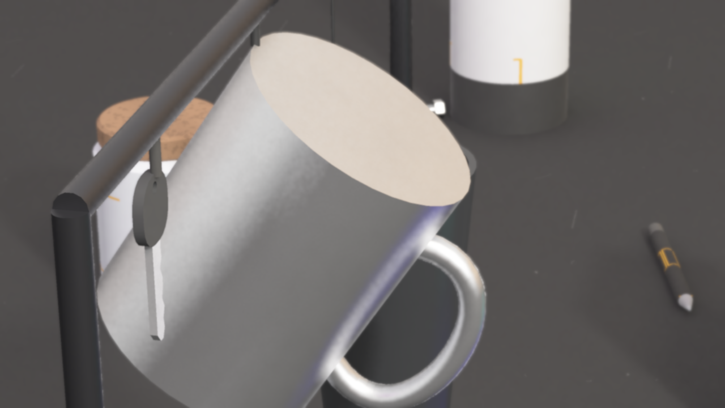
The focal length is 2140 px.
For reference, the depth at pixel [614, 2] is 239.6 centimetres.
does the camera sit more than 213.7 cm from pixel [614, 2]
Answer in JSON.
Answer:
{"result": true}
